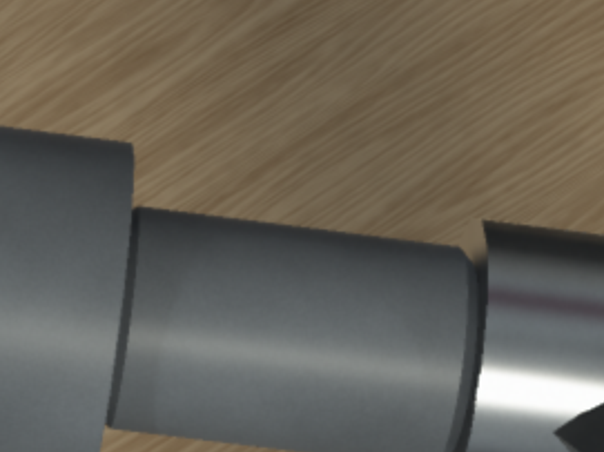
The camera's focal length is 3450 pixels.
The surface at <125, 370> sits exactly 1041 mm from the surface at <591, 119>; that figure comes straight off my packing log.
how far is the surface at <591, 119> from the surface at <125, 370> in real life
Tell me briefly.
Based on your figure, 1041 mm.
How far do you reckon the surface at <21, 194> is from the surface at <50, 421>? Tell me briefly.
It comes to 48 mm.
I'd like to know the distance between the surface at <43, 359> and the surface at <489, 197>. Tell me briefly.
I get 1038 mm.
